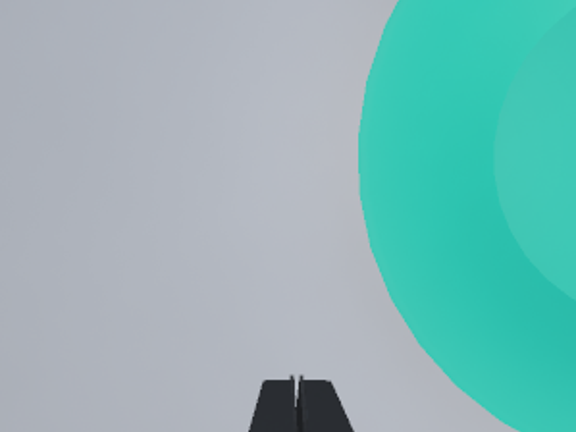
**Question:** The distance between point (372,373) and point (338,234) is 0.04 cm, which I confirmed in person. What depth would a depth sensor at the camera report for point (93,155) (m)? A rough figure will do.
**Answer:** 0.22 meters

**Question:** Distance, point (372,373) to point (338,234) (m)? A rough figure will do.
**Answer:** About 0.04 meters, going by the photo. Is 0.04 cm a typo?

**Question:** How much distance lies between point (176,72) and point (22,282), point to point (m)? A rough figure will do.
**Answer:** 0.09 meters

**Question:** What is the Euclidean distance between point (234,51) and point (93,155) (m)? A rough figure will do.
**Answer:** 0.06 meters

